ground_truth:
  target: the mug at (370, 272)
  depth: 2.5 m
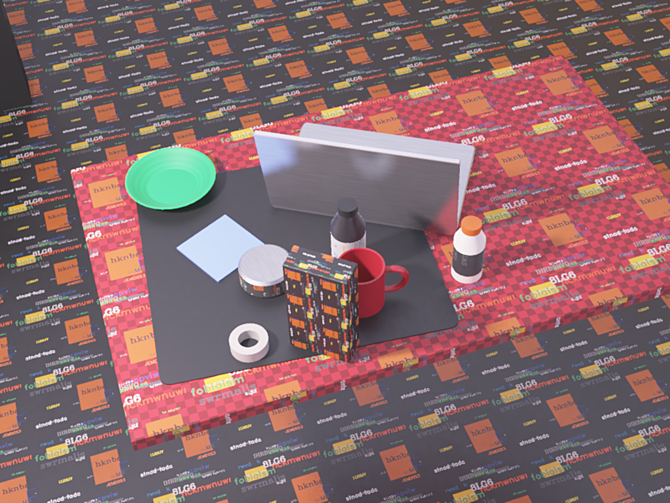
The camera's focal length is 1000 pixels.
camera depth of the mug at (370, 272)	2.5 m.
